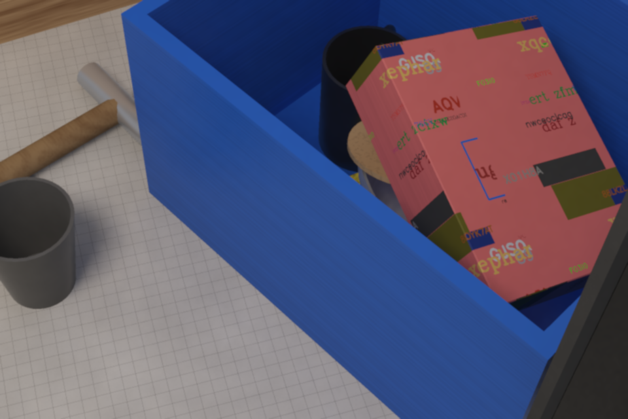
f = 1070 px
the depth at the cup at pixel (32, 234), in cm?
about 90.5 cm

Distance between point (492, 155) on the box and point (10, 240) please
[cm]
about 41 cm

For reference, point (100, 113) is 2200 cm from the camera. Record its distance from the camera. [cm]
Roughly 99.1 cm. The 2200 cm figure must have the wrong number or unit.

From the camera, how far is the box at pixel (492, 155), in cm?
about 76.1 cm

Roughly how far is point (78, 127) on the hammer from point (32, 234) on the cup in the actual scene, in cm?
about 12.4 cm

